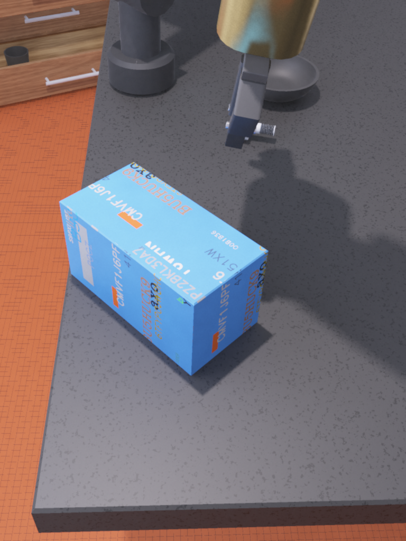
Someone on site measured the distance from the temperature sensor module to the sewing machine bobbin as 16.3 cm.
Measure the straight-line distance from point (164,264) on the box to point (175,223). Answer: approx. 3.7 cm
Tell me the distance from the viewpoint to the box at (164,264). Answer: approx. 36.8 cm
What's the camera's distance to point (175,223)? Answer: approx. 39.4 cm
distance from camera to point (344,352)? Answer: approx. 41.4 cm
